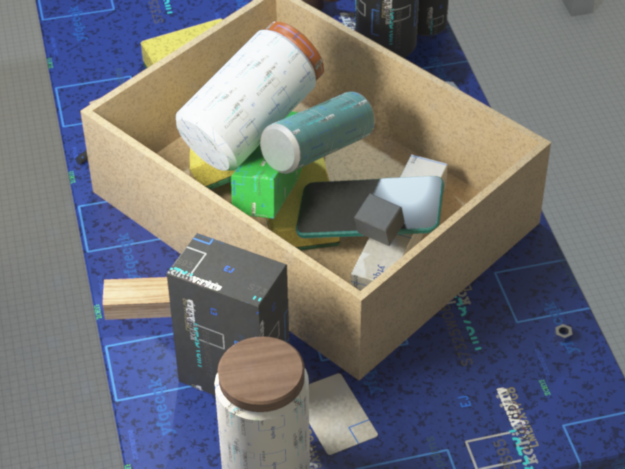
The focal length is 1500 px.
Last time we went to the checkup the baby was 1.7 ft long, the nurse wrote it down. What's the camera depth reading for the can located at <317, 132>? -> The can located at <317, 132> is at a depth of 5.1 ft.
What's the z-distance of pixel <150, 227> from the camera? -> Pixel <150, 227> is at a depth of 5.4 ft.
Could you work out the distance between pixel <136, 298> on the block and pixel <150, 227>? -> The segment joining pixel <136, 298> on the block and pixel <150, 227> has a length of 0.4 ft.
